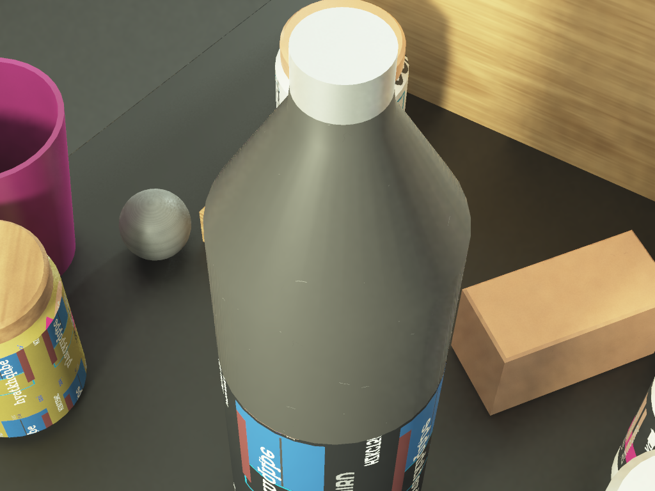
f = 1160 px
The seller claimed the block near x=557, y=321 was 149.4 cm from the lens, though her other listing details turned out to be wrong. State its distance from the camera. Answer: 56.5 cm
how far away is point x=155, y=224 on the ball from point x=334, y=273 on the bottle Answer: 29.3 cm
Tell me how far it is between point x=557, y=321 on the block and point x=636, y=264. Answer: 5.6 cm
